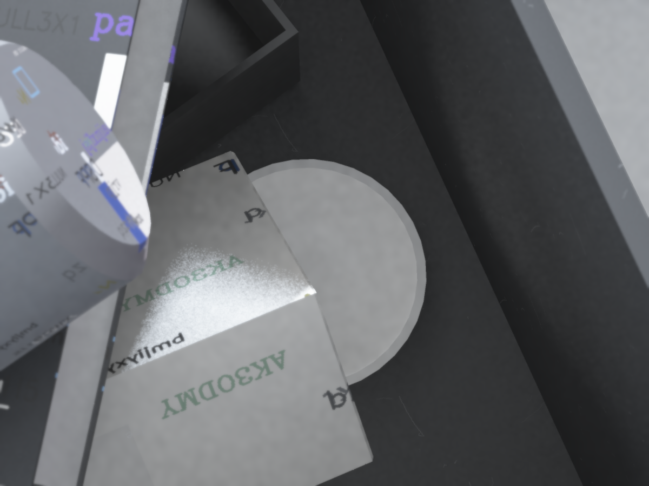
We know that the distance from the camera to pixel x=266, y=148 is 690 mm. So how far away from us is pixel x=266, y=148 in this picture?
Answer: 690 mm, as you mentioned.
